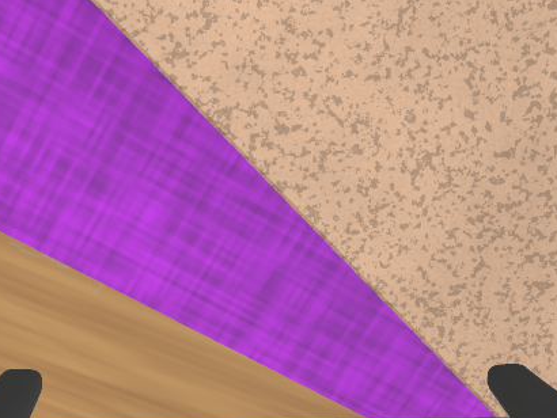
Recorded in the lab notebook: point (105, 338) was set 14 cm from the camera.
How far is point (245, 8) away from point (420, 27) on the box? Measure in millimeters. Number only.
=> 27
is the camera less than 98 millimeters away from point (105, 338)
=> nope
